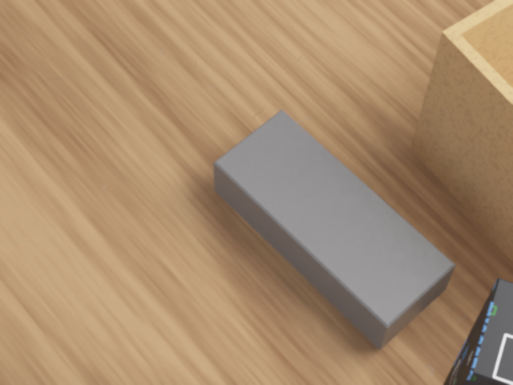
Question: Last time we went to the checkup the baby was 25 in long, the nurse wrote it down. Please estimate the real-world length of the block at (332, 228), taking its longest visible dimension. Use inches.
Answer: 5.7 in

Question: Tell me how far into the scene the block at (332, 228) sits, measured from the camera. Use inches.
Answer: 23.9 in

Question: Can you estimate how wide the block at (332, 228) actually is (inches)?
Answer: 2.5 in

